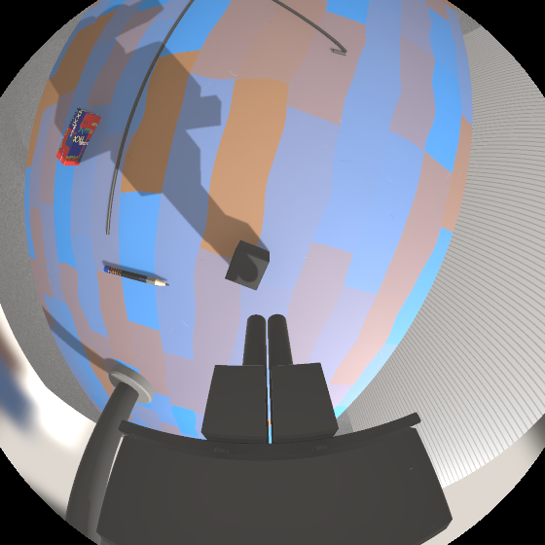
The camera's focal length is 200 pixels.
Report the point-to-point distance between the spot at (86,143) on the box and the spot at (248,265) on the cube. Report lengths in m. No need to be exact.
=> Looks like 0.23 m.
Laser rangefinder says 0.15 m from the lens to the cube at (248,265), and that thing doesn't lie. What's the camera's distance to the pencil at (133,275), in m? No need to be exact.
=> The camera is 0.17 m from the pencil at (133,275).
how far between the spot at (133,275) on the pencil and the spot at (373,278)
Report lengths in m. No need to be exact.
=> 0.24 m
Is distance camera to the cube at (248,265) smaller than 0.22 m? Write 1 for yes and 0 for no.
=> 1
